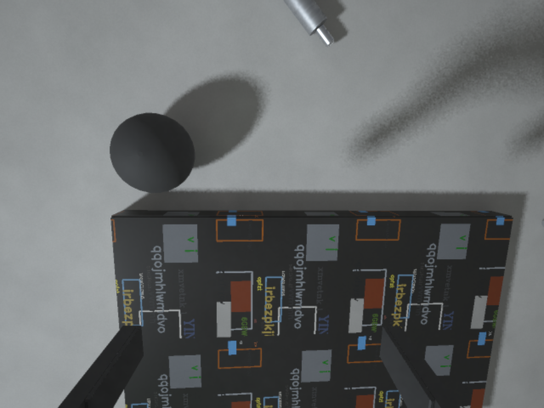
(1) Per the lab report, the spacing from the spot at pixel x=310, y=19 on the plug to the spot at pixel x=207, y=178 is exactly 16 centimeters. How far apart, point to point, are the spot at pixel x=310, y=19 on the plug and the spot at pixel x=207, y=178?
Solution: 16 centimeters
